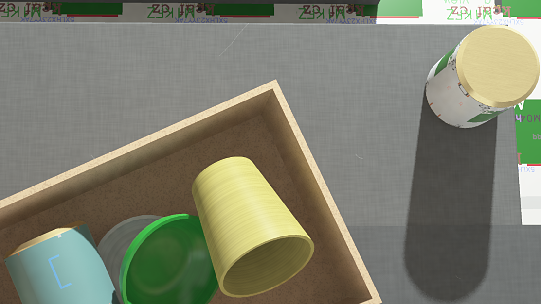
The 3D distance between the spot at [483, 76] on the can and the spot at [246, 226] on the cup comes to 24.6 centimetres.
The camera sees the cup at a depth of 71.3 centimetres.
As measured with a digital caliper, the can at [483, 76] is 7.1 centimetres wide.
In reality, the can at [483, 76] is 7.1 centimetres wide.
